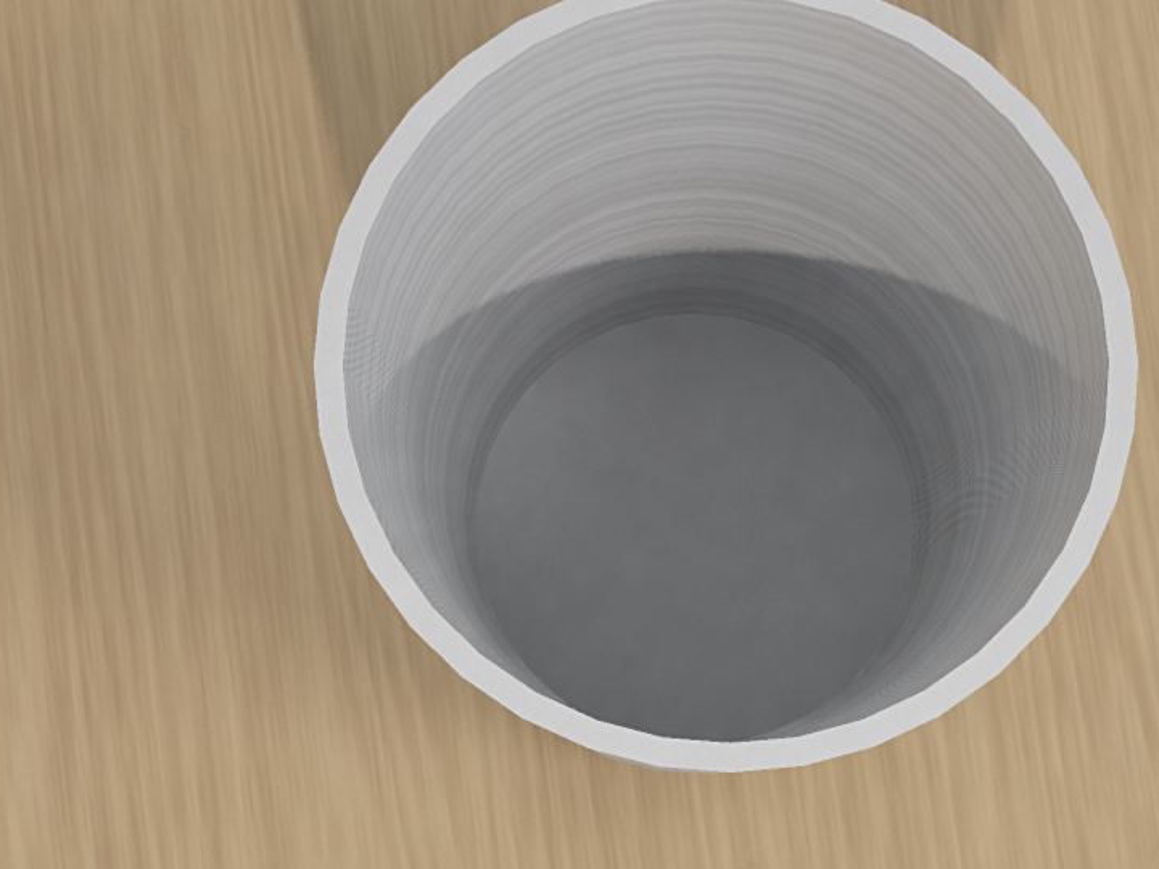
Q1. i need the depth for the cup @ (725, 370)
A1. 0.583 meters, roughly.

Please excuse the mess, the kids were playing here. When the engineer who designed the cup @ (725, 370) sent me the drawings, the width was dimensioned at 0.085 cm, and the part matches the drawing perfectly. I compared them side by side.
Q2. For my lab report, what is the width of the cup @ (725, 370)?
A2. It looks closer to 0.085 meters, so I'd double-check that 0.085 cm.

